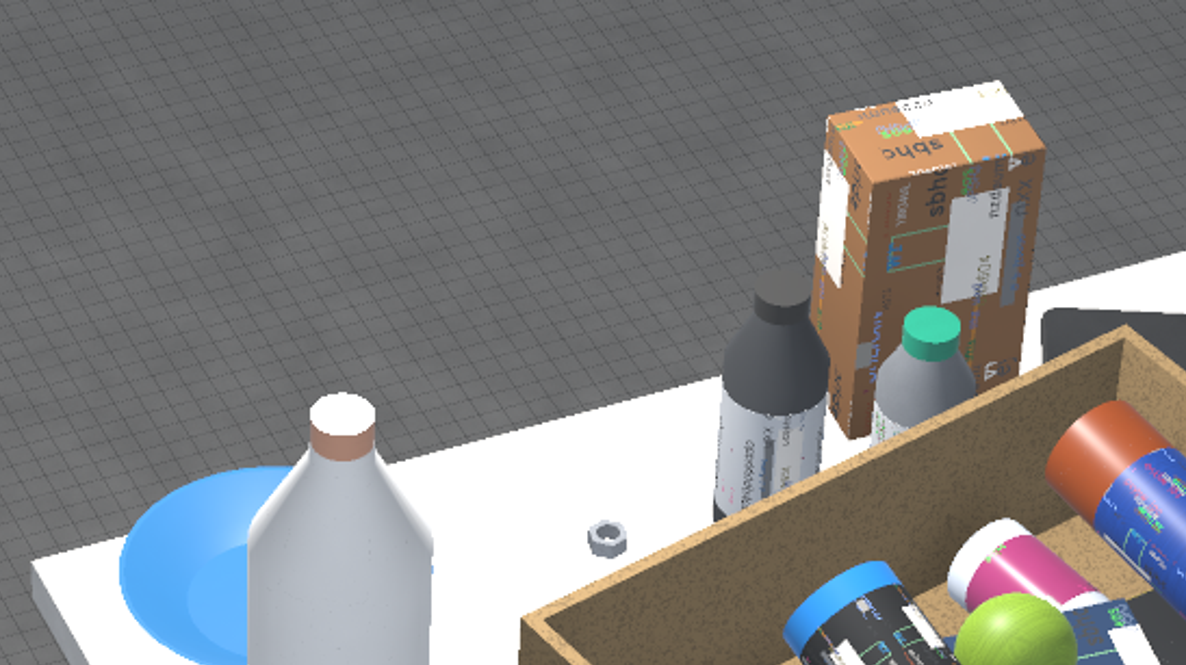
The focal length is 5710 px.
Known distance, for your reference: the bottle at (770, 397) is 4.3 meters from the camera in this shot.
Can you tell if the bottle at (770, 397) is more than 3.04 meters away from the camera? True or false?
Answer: true
